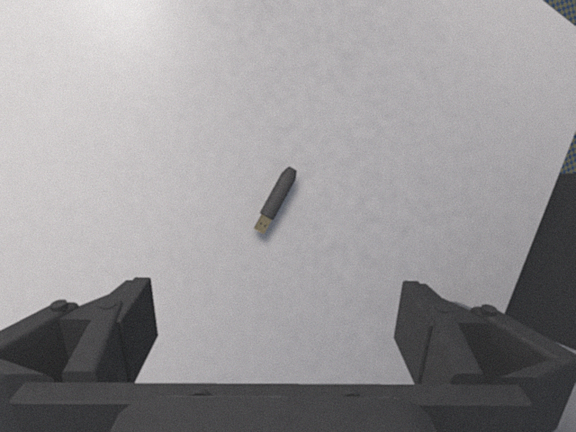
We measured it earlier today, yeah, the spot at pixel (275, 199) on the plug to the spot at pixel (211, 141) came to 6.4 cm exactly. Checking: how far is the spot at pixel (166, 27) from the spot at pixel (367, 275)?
24.6 cm.
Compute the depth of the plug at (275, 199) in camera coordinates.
25.7 cm.
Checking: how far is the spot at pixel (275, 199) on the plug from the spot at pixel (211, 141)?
6.4 cm.
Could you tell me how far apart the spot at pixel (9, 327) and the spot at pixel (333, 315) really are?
22.8 cm.
